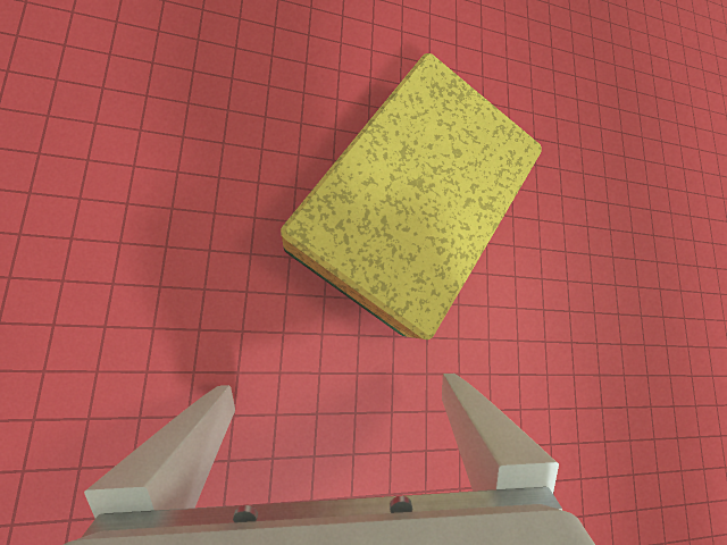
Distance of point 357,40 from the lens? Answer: 0.161 metres
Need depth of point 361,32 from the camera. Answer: 0.162 metres
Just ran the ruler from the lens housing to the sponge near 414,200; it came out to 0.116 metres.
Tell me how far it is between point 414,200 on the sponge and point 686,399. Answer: 0.192 metres
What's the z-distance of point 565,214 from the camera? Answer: 0.165 metres
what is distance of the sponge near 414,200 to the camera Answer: 0.116 metres
